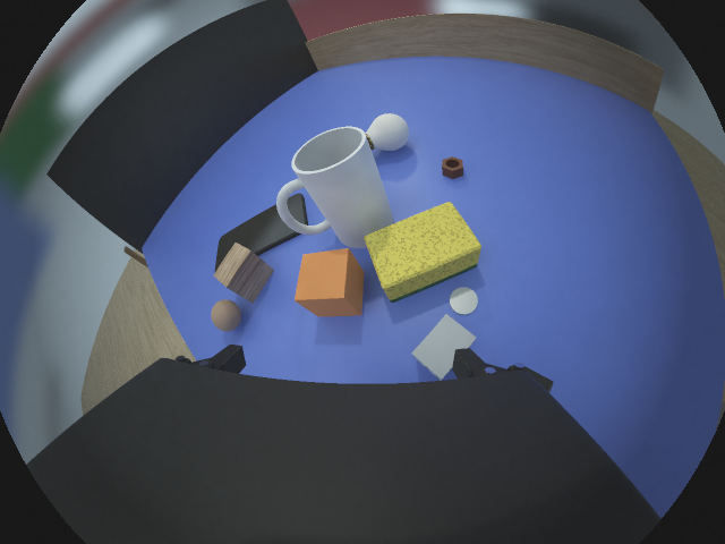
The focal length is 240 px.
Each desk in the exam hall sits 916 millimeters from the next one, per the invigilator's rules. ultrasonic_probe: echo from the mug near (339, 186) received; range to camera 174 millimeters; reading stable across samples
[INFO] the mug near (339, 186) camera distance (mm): 174
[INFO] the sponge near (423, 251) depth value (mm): 185
